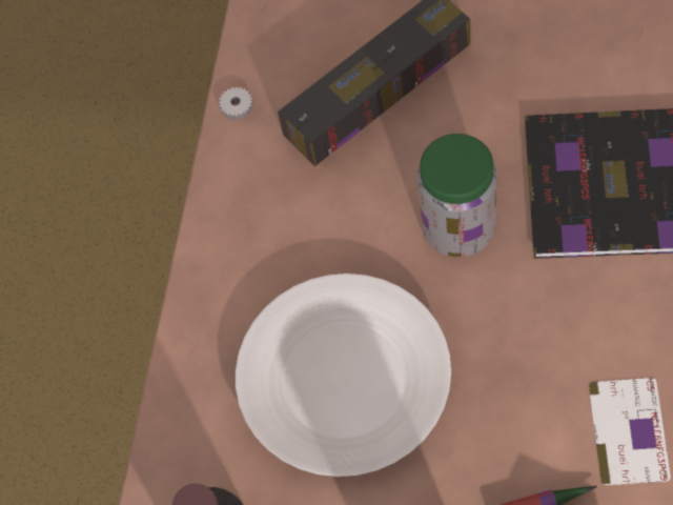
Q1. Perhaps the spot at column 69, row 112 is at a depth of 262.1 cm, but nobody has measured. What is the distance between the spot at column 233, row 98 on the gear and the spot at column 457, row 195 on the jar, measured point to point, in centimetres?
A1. 27.7 cm

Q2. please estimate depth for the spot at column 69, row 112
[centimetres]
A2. 224.2 cm

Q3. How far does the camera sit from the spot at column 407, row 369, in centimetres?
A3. 120 cm

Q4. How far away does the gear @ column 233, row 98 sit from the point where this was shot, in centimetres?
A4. 132.8 cm

